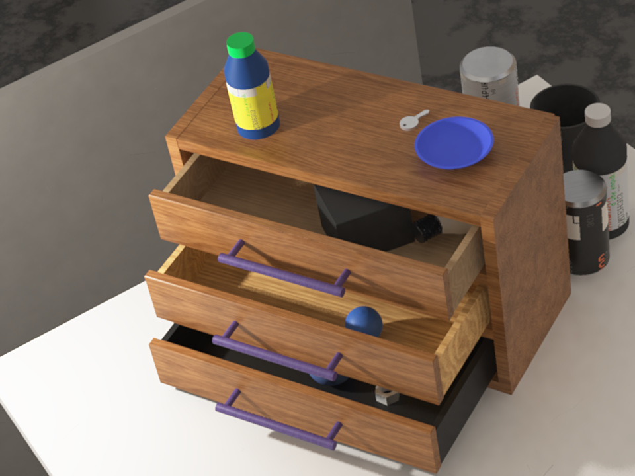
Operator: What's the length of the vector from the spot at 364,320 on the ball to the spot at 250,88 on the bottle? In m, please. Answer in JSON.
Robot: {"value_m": 0.29}
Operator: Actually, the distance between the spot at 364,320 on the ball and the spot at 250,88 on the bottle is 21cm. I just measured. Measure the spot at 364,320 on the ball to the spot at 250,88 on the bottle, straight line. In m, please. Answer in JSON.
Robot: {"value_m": 0.21}
